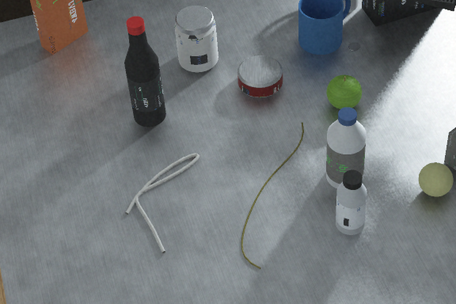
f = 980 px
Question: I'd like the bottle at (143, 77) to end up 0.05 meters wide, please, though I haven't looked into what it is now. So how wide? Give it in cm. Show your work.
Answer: Distance from the camera ~ 171.0 cm
Opposite edges: (126, 74), (159, 68)
Size in the image = sqrt((159 - 126)**2 + (74 - 68)**2) = 34 px
Real size = distance from the camera * size in the image / focal length = 171.0 * 34 / 980 = 5.9 cm
